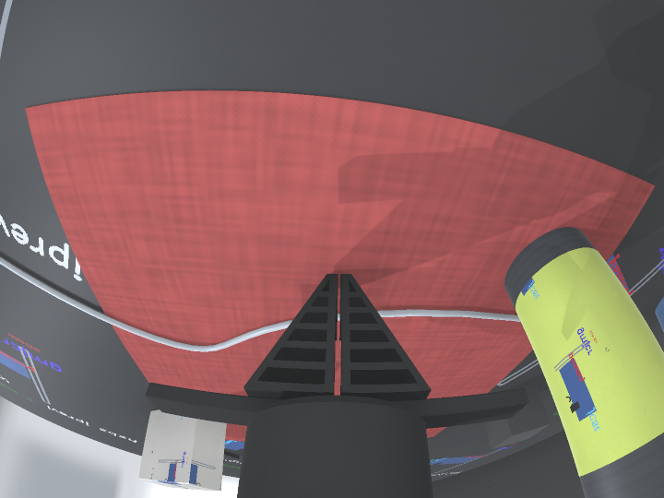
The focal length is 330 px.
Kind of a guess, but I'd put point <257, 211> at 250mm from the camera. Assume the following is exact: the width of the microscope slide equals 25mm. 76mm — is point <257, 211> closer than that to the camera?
no

